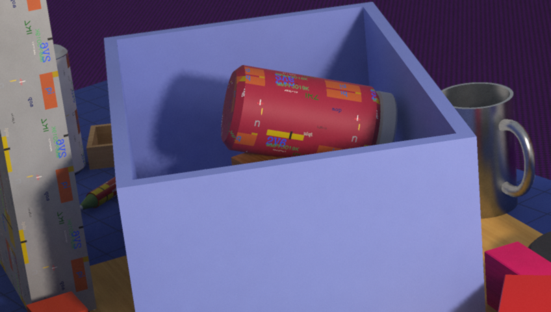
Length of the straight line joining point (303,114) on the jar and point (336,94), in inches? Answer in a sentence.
I get 1.4 inches.

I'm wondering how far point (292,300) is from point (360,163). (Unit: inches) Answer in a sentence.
The distance is about 4.6 inches.

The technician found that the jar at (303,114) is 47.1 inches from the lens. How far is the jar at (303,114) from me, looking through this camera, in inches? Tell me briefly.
Using the given value, 47.1 inches.

